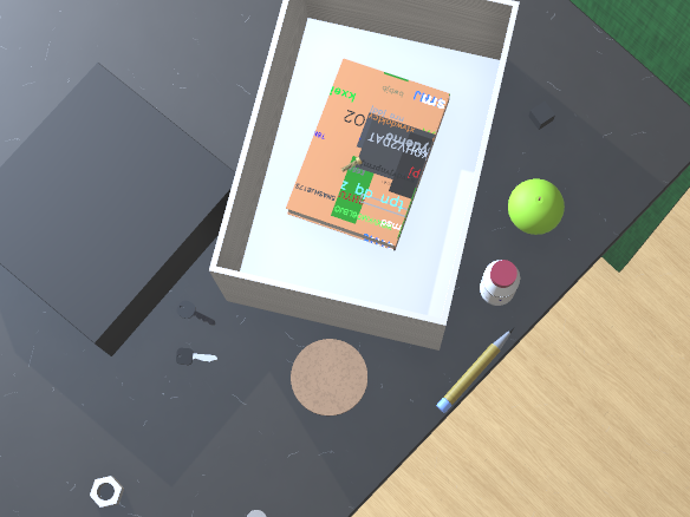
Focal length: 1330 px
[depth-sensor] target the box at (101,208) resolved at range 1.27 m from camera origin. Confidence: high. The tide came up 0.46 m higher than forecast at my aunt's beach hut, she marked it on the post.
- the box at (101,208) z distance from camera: 1.27 m
